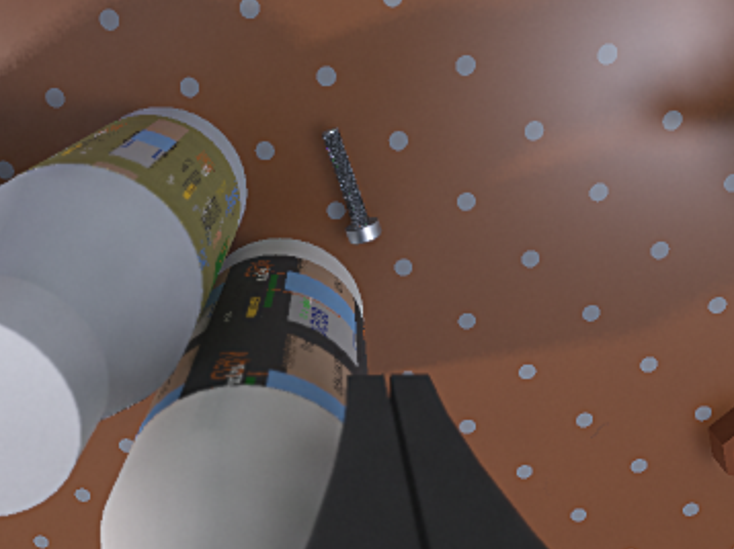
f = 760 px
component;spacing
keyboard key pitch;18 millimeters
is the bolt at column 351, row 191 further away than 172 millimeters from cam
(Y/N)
Y
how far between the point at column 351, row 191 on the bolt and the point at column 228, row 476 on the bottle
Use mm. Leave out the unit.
108
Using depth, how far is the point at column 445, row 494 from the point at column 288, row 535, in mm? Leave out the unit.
33
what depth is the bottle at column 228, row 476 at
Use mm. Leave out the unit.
112
